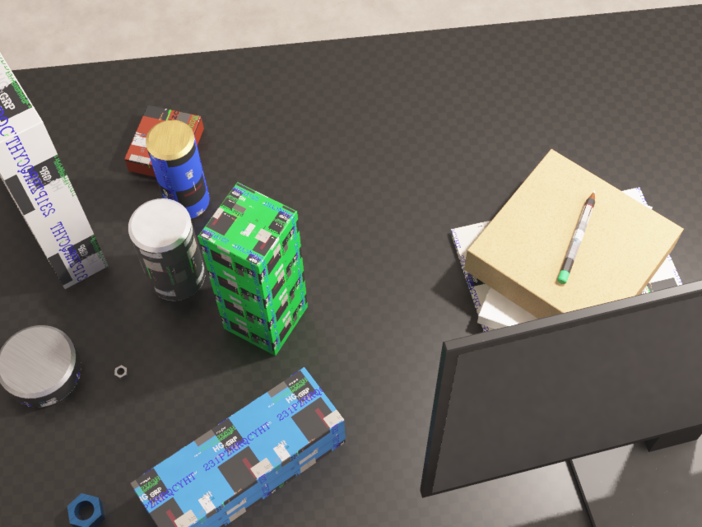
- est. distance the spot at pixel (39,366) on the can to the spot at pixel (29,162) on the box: 0.241m.
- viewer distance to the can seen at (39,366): 1.144m.
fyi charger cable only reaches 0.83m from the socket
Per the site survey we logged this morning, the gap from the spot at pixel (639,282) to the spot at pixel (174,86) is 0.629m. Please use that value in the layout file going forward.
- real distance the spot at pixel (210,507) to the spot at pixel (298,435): 0.111m.
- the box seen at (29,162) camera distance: 1.023m.
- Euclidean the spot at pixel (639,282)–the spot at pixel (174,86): 0.629m.
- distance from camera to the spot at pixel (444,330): 1.197m.
